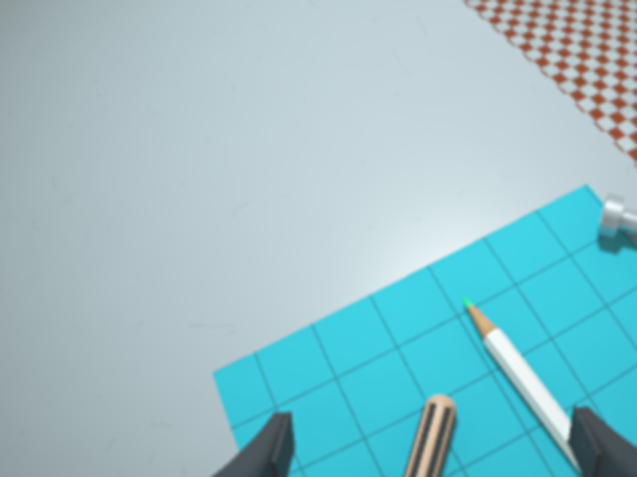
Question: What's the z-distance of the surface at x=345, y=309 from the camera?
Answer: The surface at x=345, y=309 sits about 27.8 cm away.

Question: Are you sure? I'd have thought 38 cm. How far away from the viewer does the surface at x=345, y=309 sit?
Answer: 27.8 cm, roughly.

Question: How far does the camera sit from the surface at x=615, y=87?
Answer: That's 119.8 cm.

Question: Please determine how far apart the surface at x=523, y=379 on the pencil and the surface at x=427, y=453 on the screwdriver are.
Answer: It's about 5.4 cm.

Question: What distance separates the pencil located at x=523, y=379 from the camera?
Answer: The depth is 22.5 cm.

